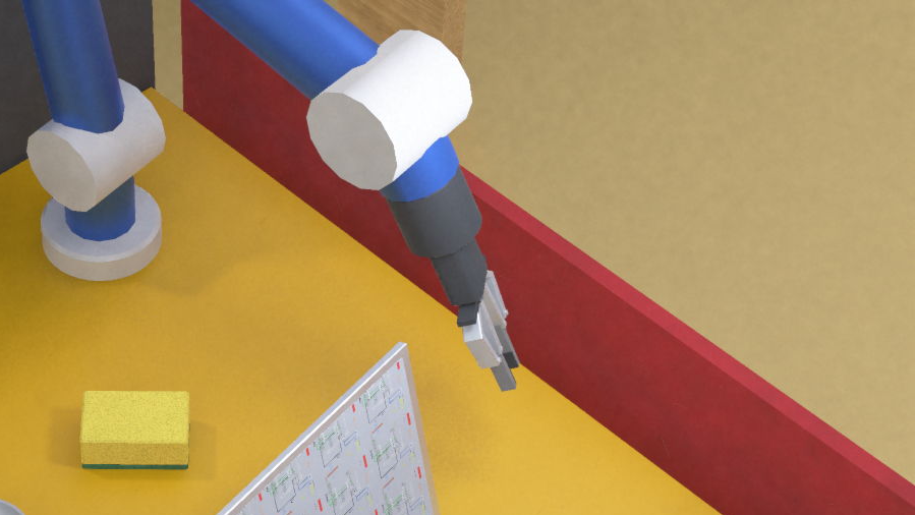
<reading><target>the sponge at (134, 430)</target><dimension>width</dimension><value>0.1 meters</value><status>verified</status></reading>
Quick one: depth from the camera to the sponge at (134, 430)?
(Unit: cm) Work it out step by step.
Actual size ≈ 10.0 cm (as stated)
Edge pixels: (80, 430), (188, 430)
Size in pixels = 188 - 80 = 108 px
Focal length ≈ 2480 px
Distance = focal length · actual size / size in pixels = 2480 · 10.0 / 108 = 229.6 cm
